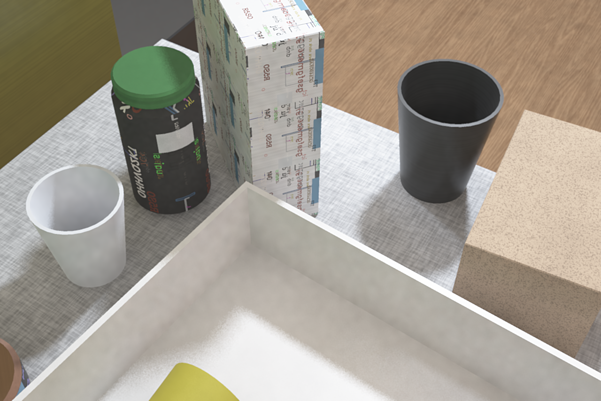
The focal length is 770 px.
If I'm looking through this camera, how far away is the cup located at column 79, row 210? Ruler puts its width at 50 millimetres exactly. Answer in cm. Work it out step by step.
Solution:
Physical span = 5.0 cm (given)
Opposite edges: (48, 247), (123, 199)
Apparent span = sqrt((123 - 48)**2 + (247 - 199)**2) = 89 px
Depth = focal length * physical span / apparent span = 770 * 5.0 / 89 = 43.3 cm
